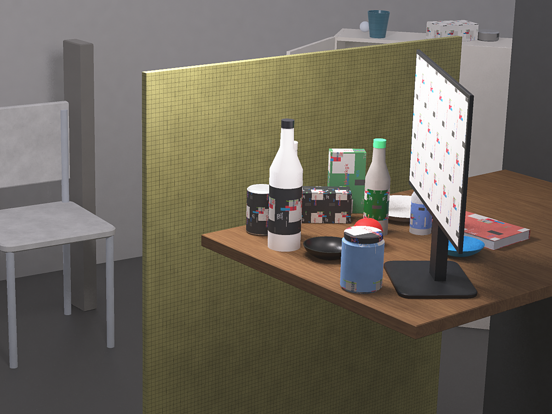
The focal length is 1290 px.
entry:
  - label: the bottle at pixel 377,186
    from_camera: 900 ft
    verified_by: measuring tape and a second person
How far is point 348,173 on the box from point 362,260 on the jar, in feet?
~1.9 ft
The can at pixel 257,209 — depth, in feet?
~10 ft
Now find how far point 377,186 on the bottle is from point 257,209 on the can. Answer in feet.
~0.9 ft
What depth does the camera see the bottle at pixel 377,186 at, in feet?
Roughly 10.1 ft. The 900 ft figure must have the wrong number or unit.
